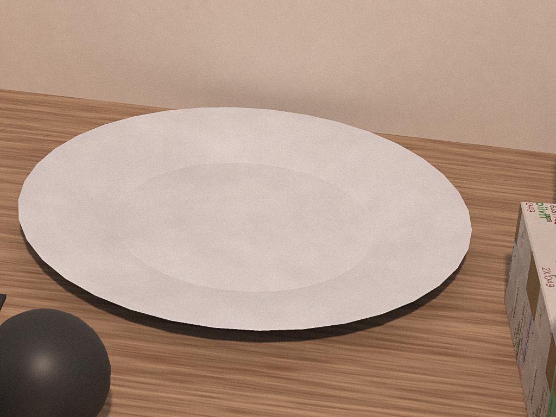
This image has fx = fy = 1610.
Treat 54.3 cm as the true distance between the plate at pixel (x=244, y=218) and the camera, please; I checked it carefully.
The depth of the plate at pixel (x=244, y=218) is 54.3 cm.
